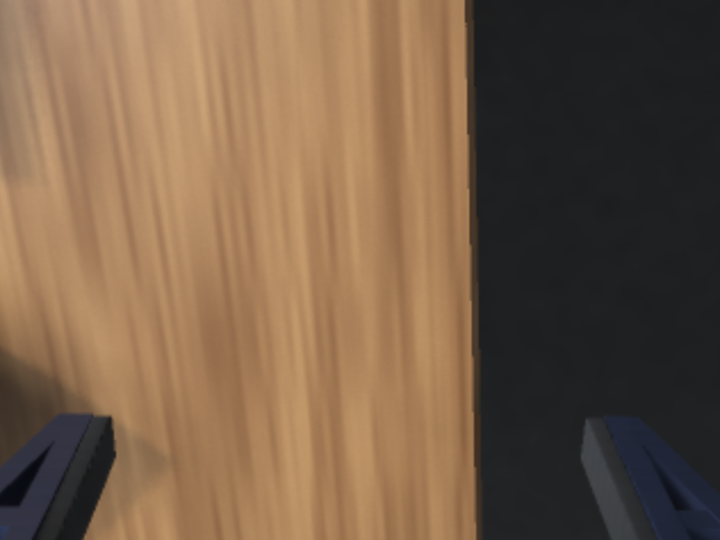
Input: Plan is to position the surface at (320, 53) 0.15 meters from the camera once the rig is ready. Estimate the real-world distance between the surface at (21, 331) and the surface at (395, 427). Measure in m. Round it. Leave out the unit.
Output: 0.1
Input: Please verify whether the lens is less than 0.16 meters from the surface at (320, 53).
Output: No
